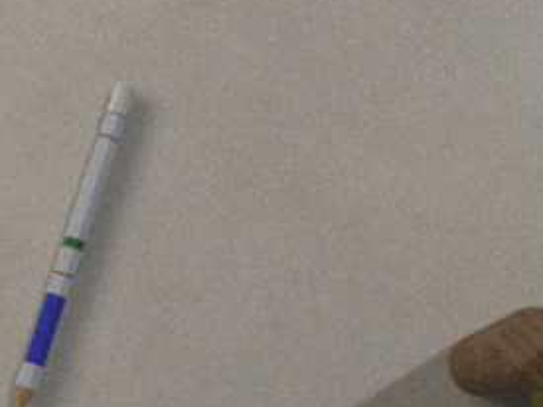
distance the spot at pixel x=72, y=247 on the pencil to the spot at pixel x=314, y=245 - 9.4 centimetres.
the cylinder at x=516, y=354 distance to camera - 22.4 centimetres.
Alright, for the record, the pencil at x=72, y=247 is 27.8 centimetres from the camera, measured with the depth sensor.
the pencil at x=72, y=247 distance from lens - 27.8 centimetres.
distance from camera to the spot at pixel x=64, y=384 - 27.2 centimetres.
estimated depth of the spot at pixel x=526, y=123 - 29.5 centimetres.
